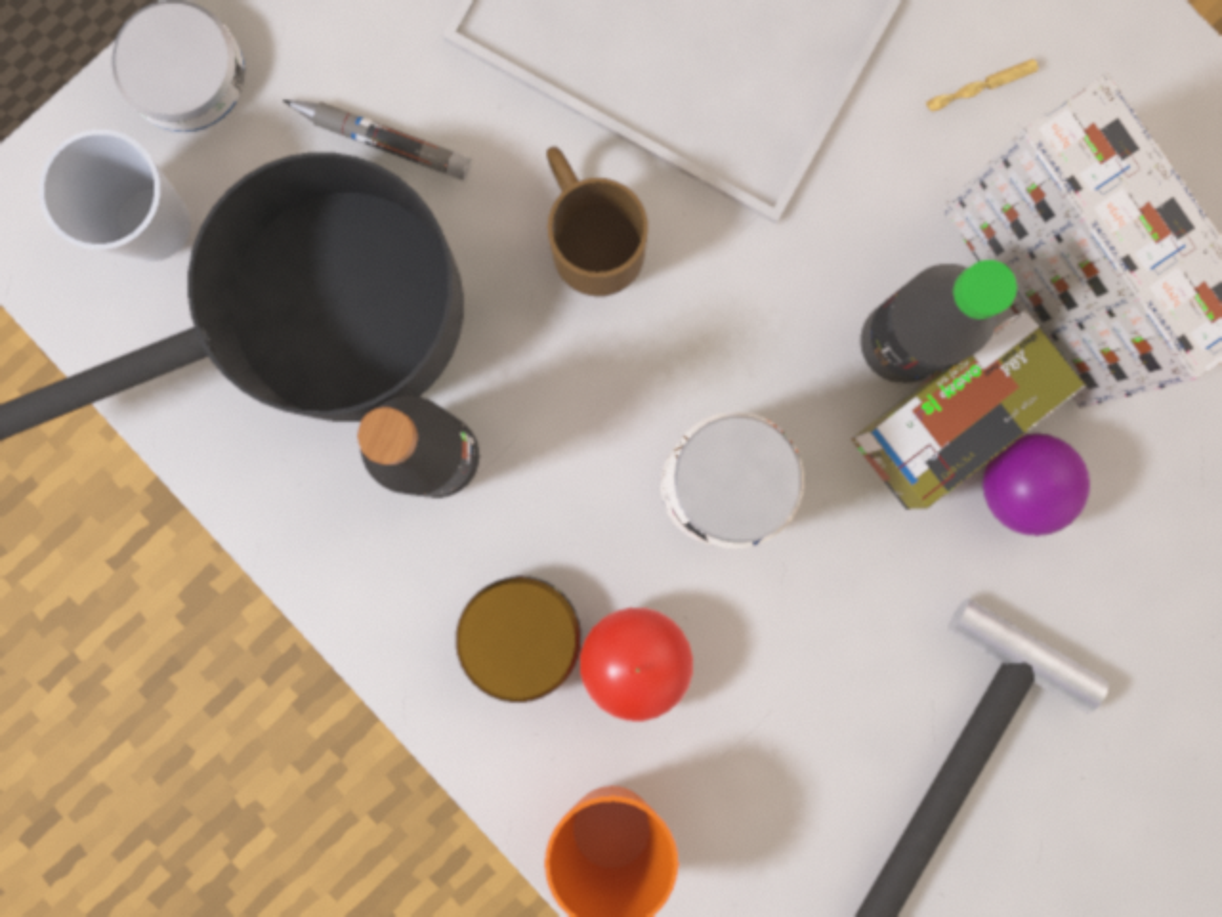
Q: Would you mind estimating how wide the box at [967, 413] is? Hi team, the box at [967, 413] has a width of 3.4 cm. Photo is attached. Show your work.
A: Real size ~ 3.4 cm (from the question)
So the width is 3.4 cm.
